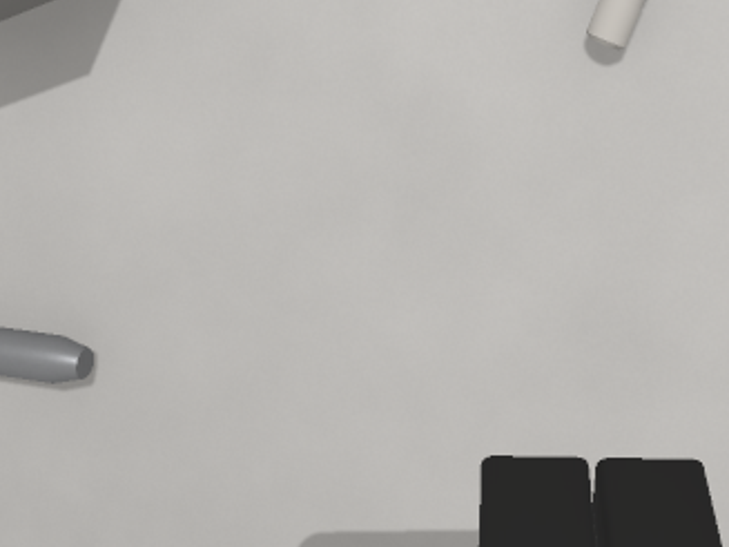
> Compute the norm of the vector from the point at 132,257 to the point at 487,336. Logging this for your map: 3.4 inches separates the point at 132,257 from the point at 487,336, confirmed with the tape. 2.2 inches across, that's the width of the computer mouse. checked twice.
3.4 inches
